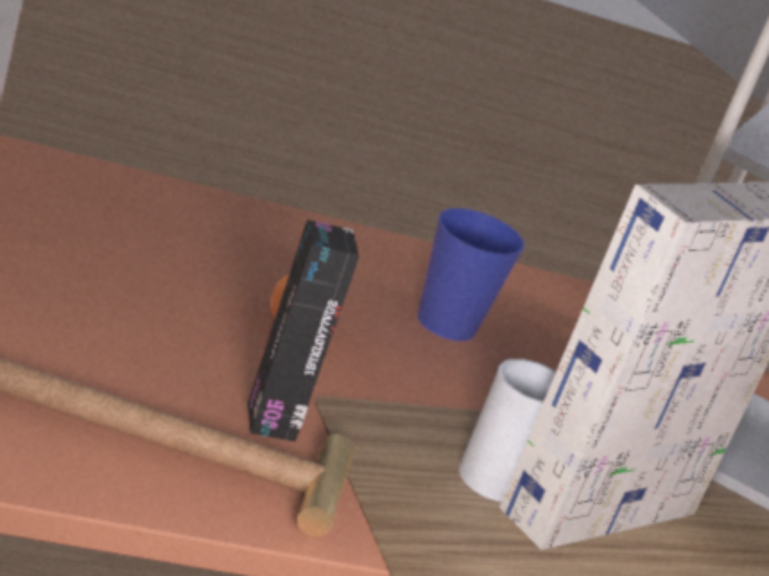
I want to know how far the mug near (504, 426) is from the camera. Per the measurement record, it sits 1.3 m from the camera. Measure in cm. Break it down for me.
Distance = 130.0 cm (from the question)
No estimate is needed, so the answer is 130.0 cm.
